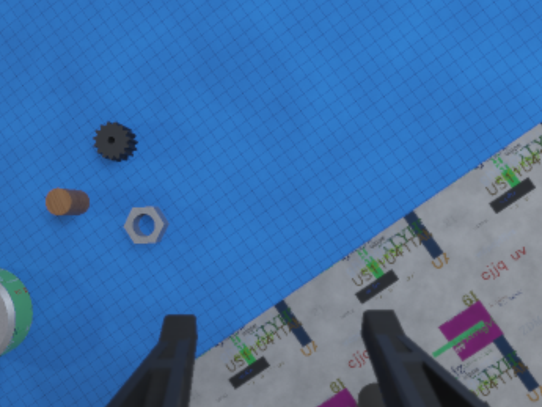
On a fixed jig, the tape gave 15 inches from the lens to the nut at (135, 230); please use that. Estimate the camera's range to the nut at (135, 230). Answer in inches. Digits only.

15

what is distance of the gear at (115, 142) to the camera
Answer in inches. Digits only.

14.7

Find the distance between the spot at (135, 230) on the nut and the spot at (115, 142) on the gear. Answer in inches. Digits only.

3

